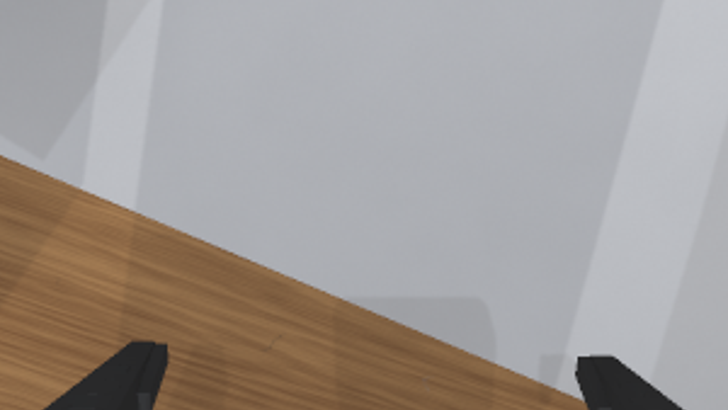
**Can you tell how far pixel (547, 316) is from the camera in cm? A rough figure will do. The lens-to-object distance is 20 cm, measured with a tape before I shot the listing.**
20 cm

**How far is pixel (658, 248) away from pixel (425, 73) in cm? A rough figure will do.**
7 cm

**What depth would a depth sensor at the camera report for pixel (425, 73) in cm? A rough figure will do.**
17 cm

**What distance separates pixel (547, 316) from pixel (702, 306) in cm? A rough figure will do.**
4 cm

